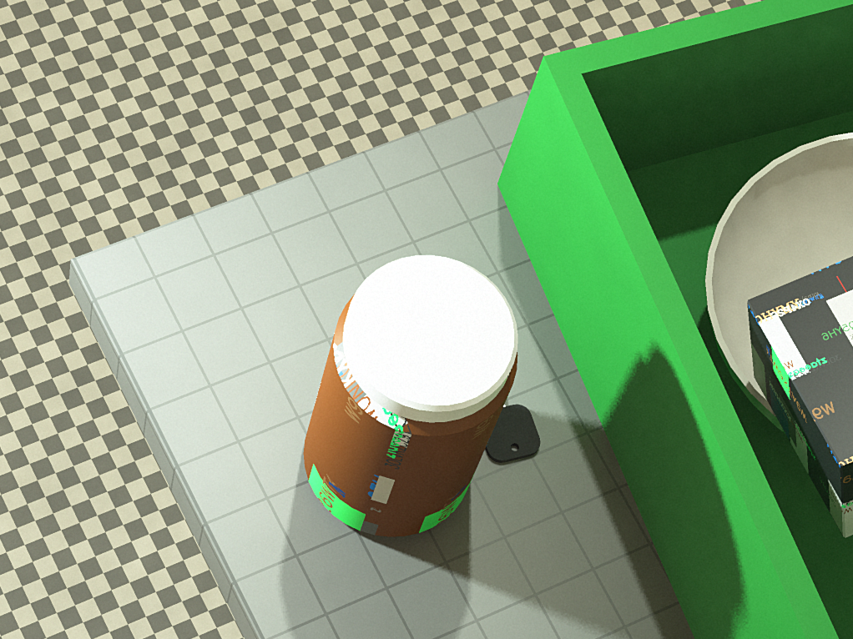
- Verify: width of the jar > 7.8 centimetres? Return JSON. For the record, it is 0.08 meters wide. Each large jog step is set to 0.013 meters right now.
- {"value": true}
